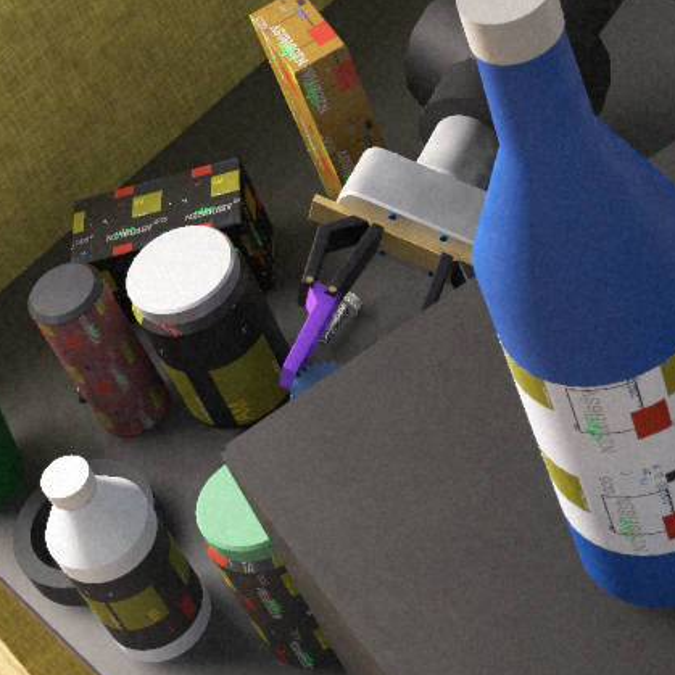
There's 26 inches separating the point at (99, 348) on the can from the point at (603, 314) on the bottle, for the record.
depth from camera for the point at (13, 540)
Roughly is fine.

50 inches

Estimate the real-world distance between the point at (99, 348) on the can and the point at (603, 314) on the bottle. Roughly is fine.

26 inches

